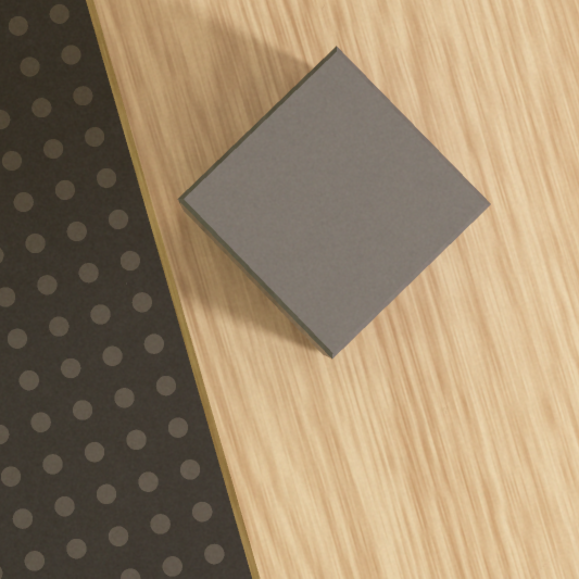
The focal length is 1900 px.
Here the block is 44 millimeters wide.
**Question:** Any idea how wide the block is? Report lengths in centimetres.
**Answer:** 4.4 centimetres

